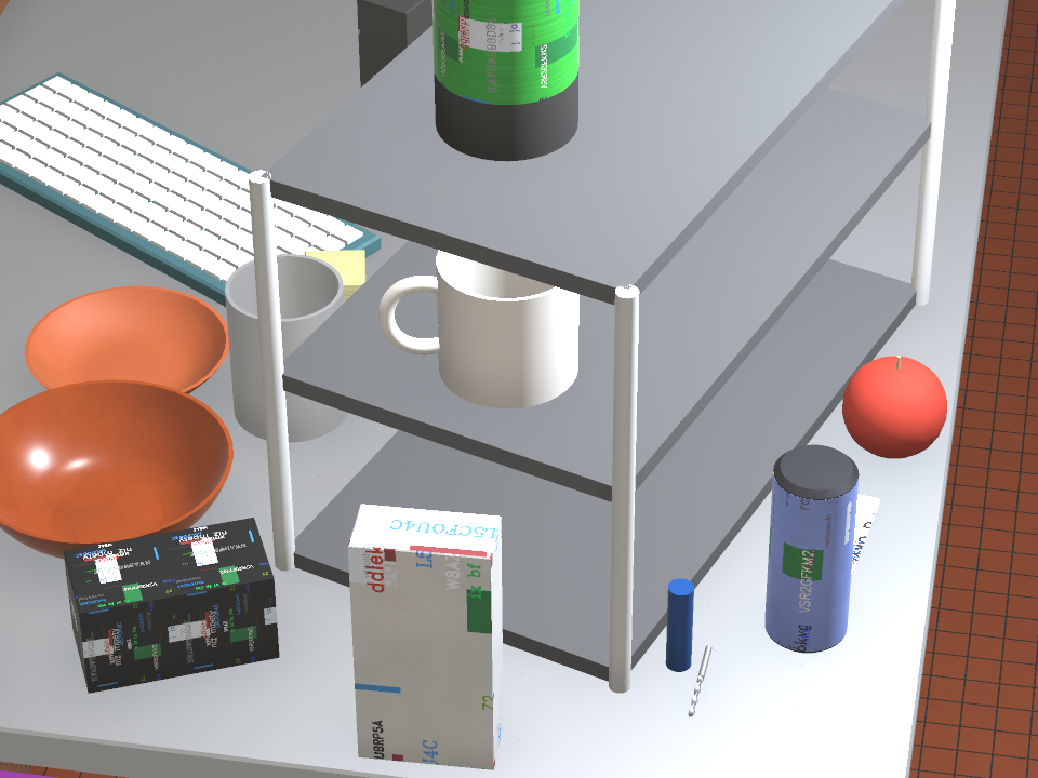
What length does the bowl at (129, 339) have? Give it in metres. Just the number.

0.14

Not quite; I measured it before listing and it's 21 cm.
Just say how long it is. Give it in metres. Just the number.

0.21

